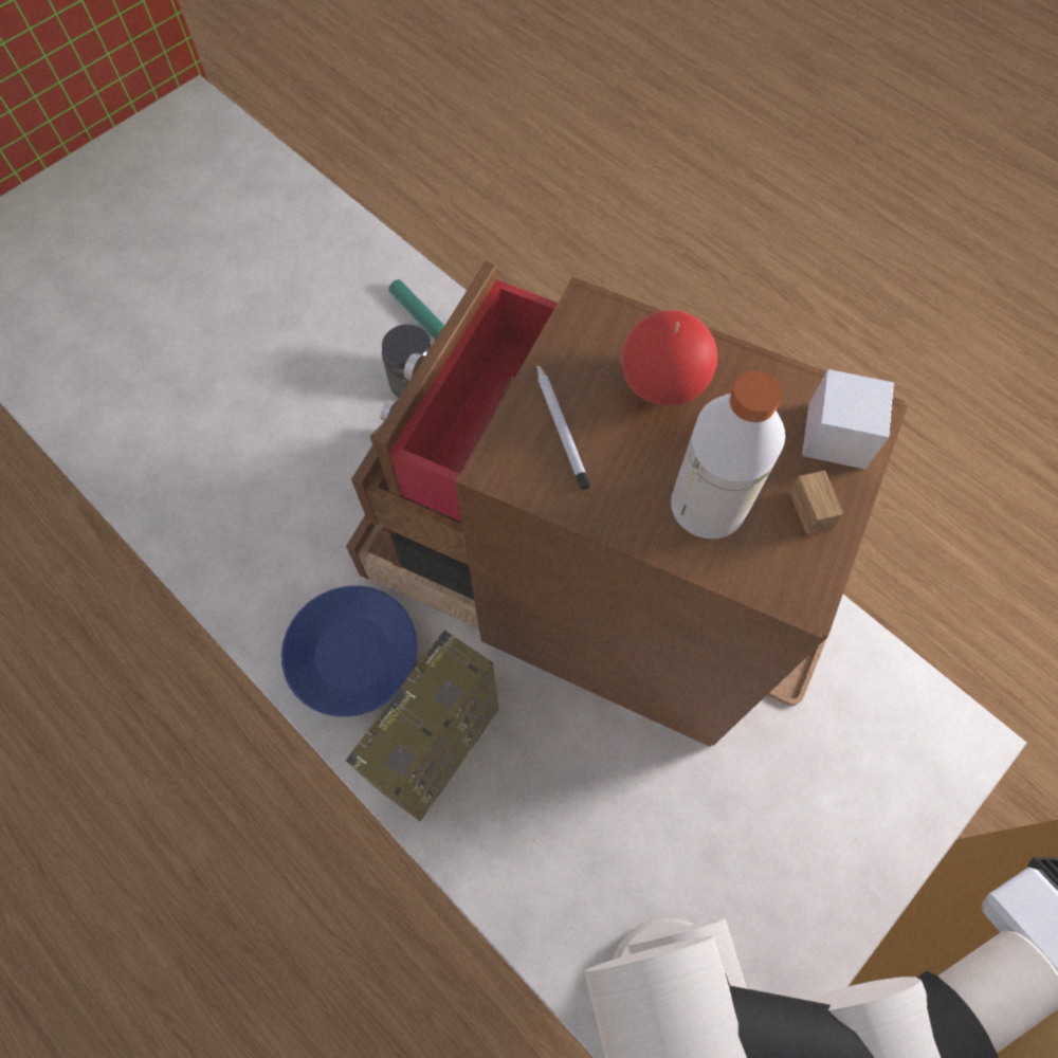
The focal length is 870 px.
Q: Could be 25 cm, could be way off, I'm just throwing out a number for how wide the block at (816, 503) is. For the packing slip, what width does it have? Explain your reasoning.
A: Distance ≈ 67.0 cm
Edges: (796, 510), (835, 495)
Size in pixels = √((835 − 796)² + (510 − 495)²) = 42 px
Physical size = distance × size in pixels ÷ focal length = 67.0 × 42 ÷ 870 = 3.2 cm
